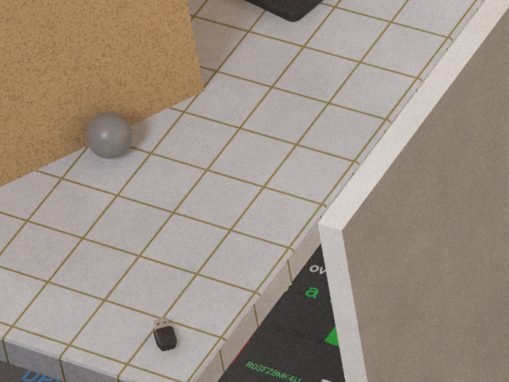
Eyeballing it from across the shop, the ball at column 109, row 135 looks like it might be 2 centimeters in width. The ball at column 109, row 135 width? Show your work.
Depth: about 348.1 cm
Edges: (93, 118), (126, 151)
Size in the image = sqrt((126 - 93)^2 + (151 - 118)^2) = 47 px
Focal length: about 4160 px
Actual size = depth * size in the image / focal length = 348.1 * 47 / 4160 = 3.9 cm
